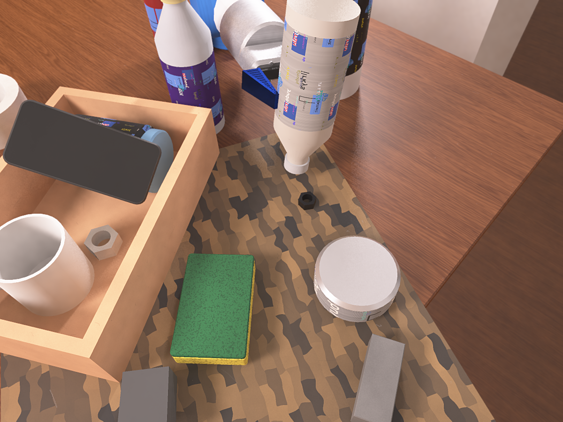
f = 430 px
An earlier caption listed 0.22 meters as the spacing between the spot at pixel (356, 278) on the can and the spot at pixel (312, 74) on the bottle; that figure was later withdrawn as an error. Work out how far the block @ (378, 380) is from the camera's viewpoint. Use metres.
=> approximately 0.373 meters
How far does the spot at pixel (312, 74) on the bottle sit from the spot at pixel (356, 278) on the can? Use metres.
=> approximately 0.199 meters
